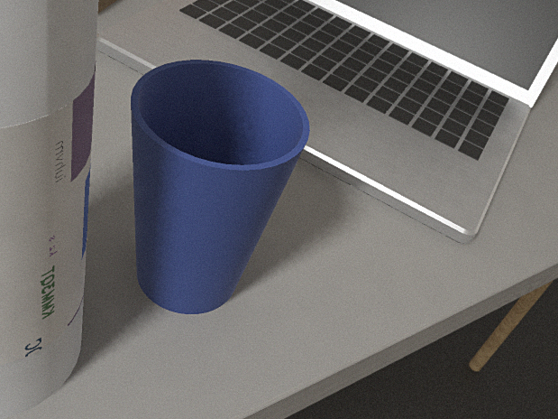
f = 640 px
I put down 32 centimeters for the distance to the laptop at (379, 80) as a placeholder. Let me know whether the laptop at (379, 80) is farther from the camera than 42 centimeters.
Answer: yes
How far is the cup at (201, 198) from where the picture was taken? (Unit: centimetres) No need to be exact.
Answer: 26
